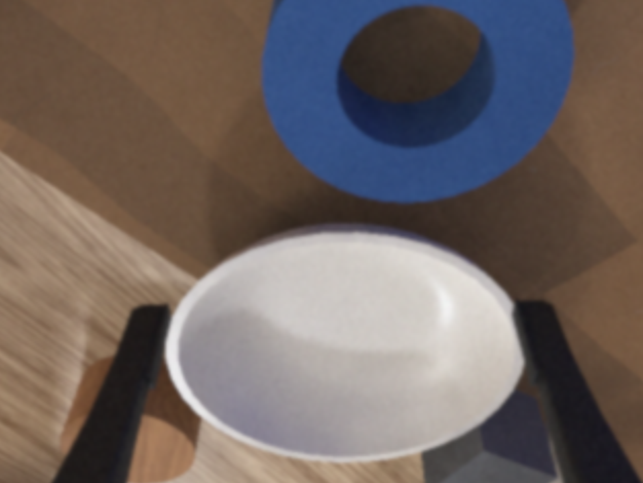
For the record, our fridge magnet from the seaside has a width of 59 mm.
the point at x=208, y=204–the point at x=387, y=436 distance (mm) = 97
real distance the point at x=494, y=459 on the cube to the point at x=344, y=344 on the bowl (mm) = 57
